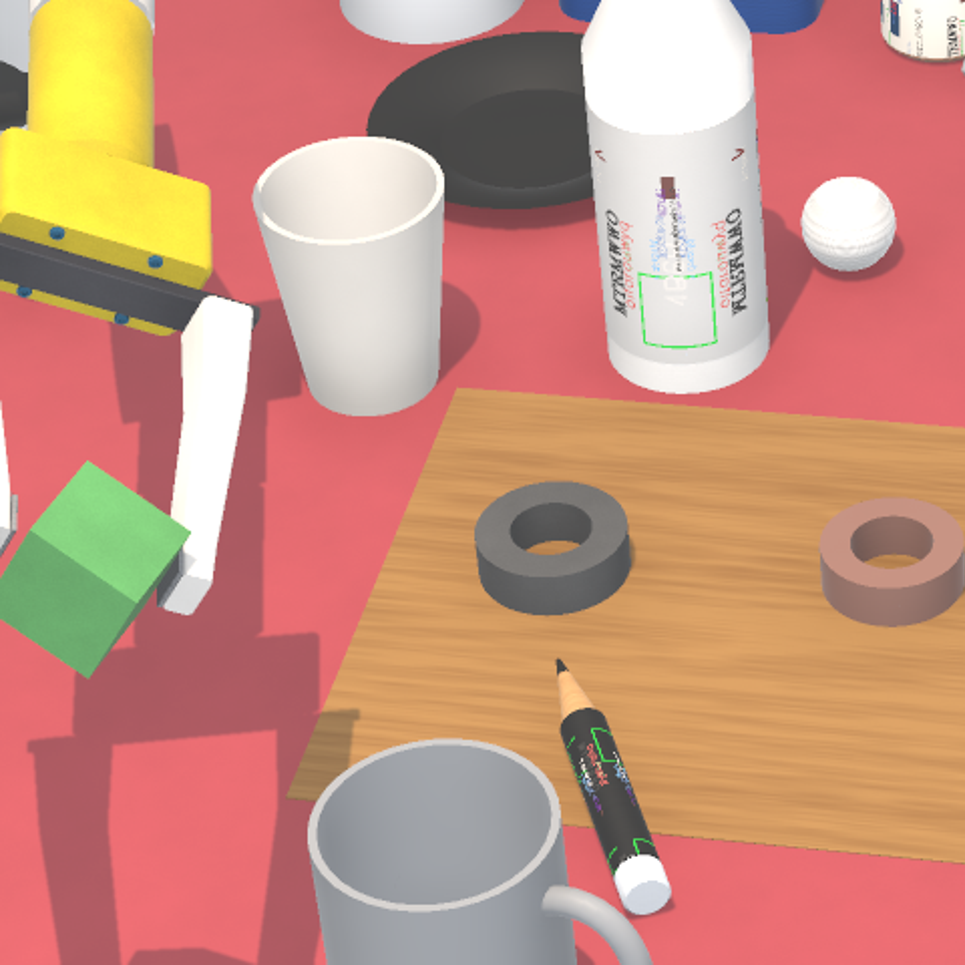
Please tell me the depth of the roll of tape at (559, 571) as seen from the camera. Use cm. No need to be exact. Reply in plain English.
Measured from the camera, the roll of tape at (559, 571) is 160 centimeters away.

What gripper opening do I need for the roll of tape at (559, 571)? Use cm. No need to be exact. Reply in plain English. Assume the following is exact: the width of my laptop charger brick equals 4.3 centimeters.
The roll of tape at (559, 571) measures 6 centimeters across.

